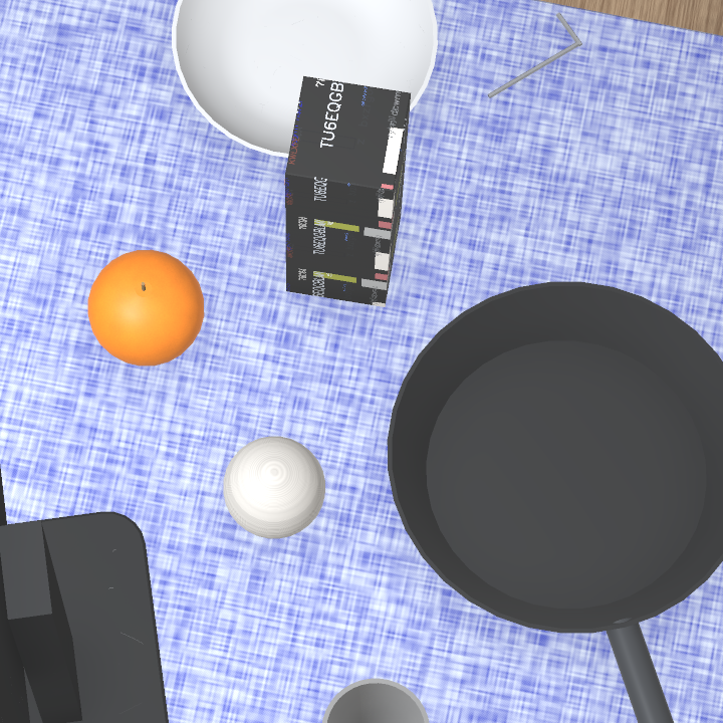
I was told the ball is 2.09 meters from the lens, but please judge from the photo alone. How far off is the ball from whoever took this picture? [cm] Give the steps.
Physical size ≈ 6.5 cm
Edges: (238, 523), (309, 451)
Size in the image = √((309 - 238)² + (523 - 451)²) = 101 px
Focal length ≈ 3200 px
Distance = focal length · physical size / size in the image = 3200 · 6.5 / 101 = 205.9 cm
